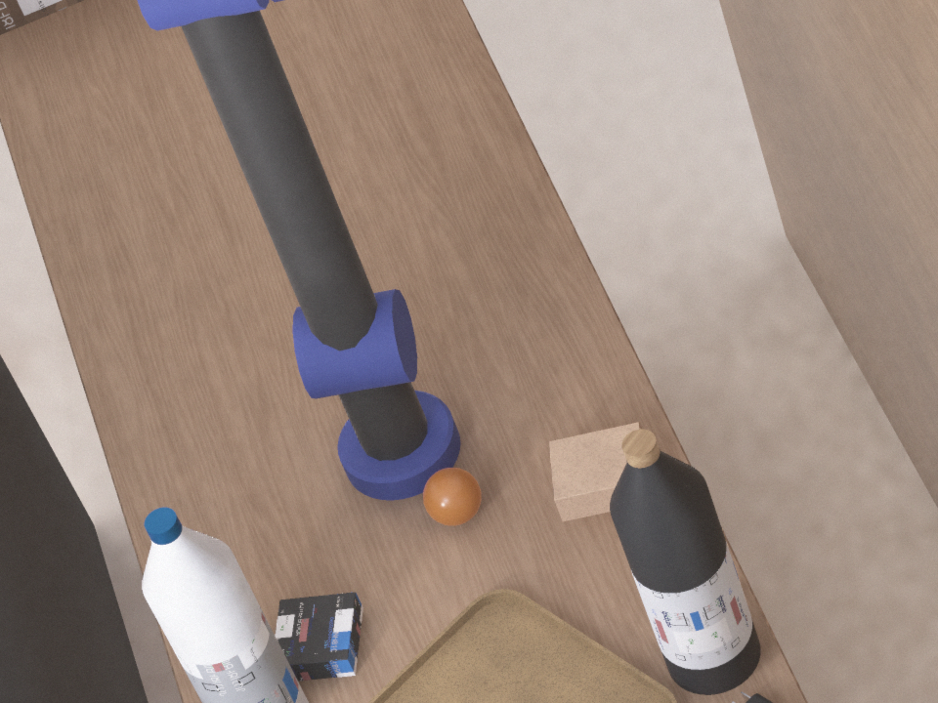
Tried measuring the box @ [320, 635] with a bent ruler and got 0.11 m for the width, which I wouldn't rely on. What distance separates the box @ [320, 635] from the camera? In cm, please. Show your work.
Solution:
Actual span ≈ 7.8 cm
Edge pixels: (278, 641), (360, 633)
Span in the image = √((360 − 278)² + (641 − 633)²) = 82 px
Focal length ≈ 3390 px
Distance = focal length × actual span ÷ span in the image = 3390 × 7.8 ÷ 82 = 322.5 cm
